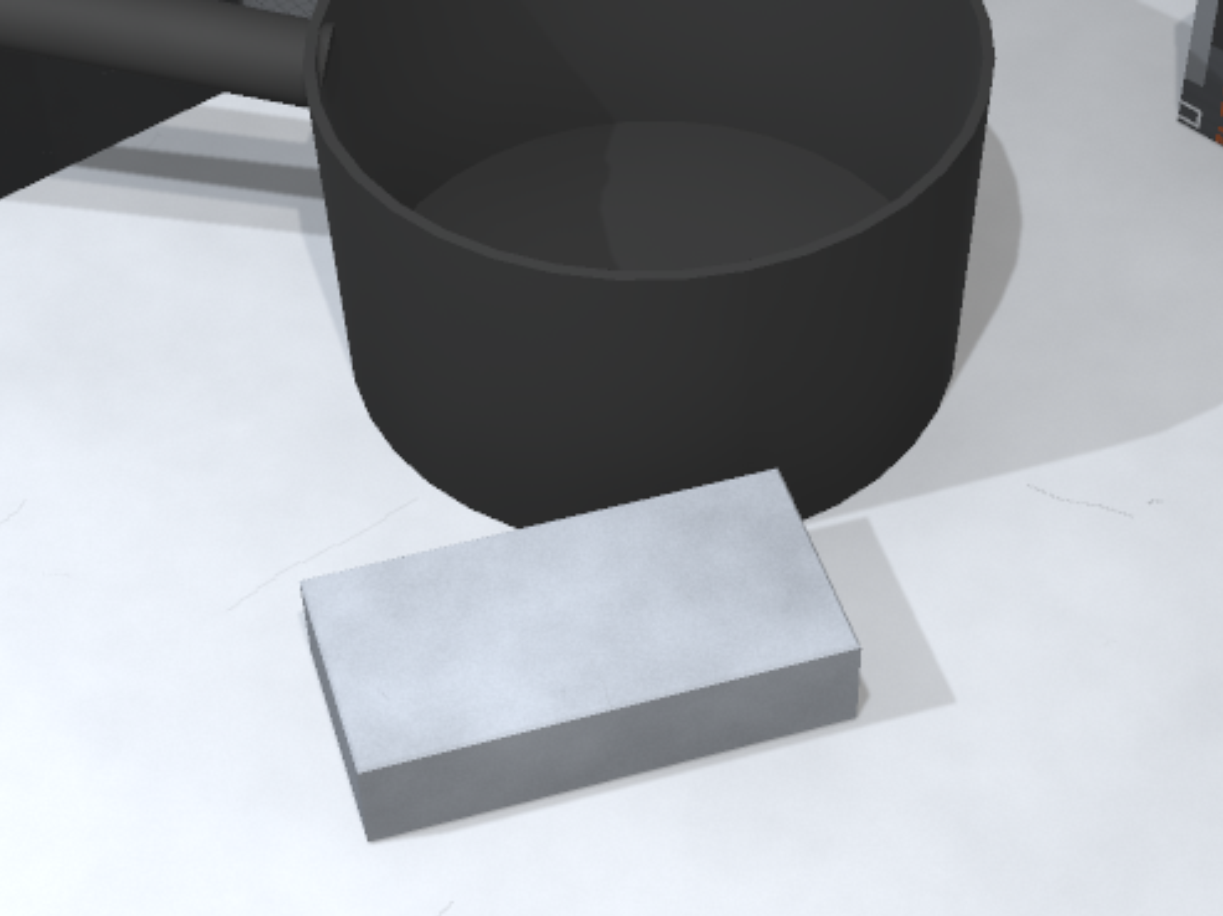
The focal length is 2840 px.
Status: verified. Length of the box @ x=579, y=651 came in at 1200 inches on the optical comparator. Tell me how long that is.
About 5 inches, going by the photo. Is 1200 inches a typo?
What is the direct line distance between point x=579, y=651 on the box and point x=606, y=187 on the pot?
Around 8 inches.
